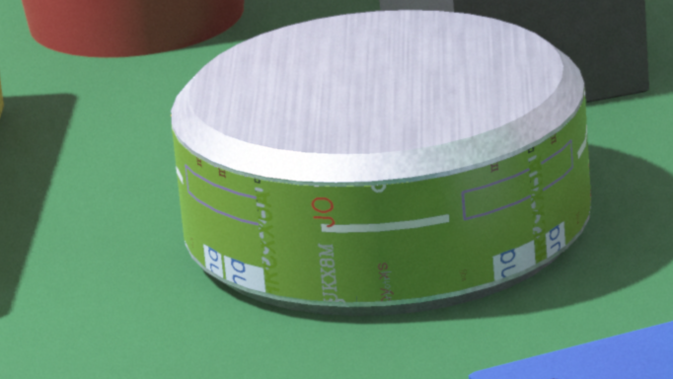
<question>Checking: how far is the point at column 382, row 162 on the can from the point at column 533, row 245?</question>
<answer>Close to 38 mm.</answer>
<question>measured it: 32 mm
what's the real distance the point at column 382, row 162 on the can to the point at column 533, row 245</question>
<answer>Using the given value, 32 mm.</answer>
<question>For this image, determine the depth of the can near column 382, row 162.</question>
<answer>538 mm.</answer>
